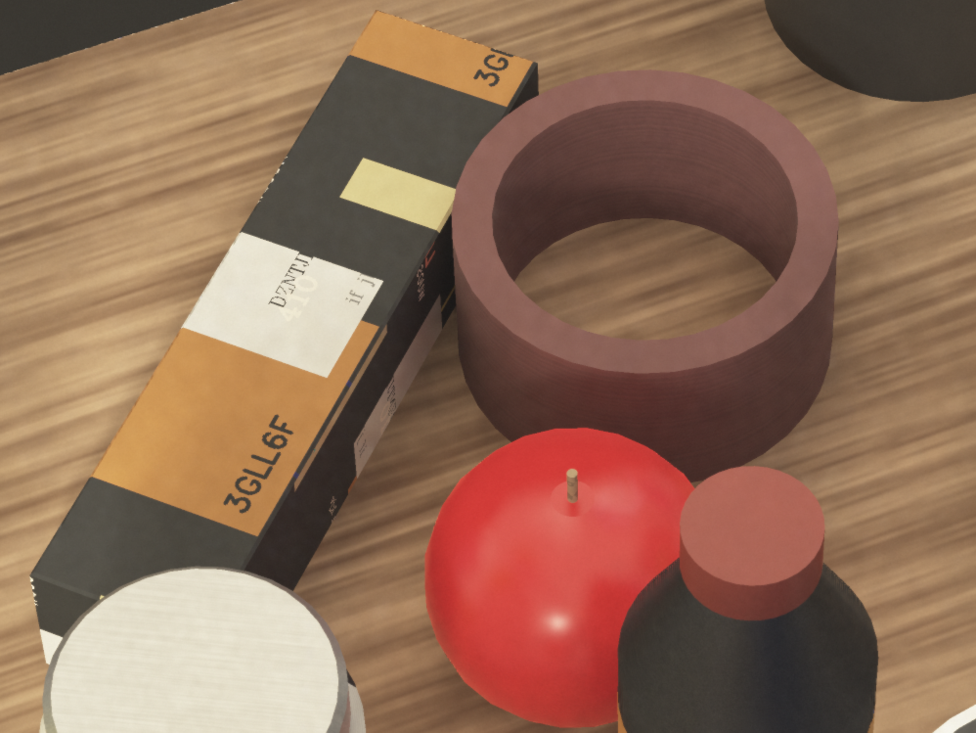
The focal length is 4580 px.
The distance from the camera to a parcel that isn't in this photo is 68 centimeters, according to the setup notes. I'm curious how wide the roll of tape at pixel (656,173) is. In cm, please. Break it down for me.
Depth ≈ 112.9 cm
Endpoints: (454, 263), (834, 285)
Span in the image = sqrt((834 - 454)^2 + (285 - 263)^2) = 381 px
Physical span = depth * span in the image / focal length = 112.9 * 381 / 4580 = 9.4 cm
